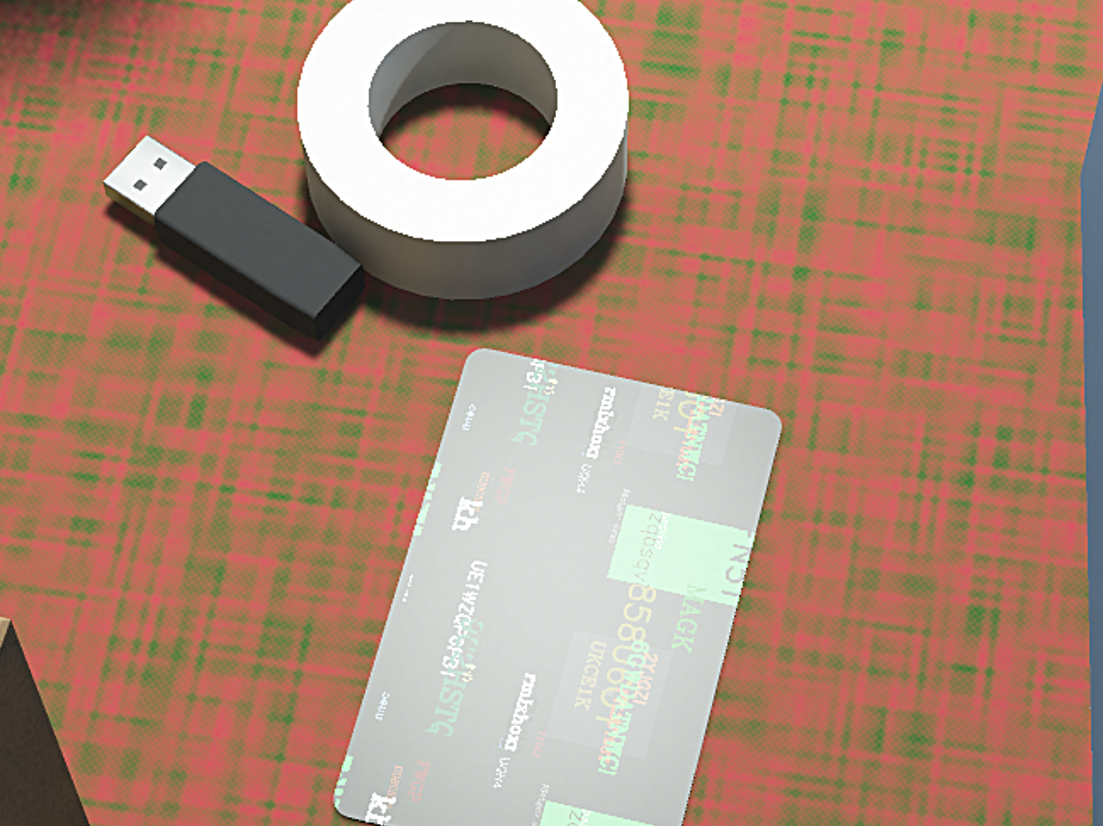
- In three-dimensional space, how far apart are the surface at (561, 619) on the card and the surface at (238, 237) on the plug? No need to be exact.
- 0.09m
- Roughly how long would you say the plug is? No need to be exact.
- 0.05m
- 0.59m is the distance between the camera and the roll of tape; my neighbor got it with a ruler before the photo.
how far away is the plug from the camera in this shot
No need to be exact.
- 0.57m
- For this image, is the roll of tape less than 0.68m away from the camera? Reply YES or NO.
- YES
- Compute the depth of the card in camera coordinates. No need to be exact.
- 0.55m
